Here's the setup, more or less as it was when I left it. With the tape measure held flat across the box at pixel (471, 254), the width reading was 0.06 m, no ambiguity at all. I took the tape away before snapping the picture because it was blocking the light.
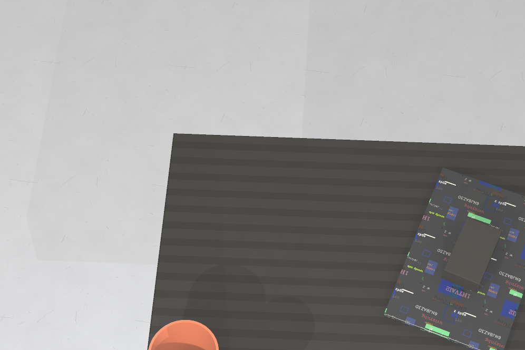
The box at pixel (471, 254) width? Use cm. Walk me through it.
Actual size = 6.0 cm (your figure)
So the width is 6.0 cm.
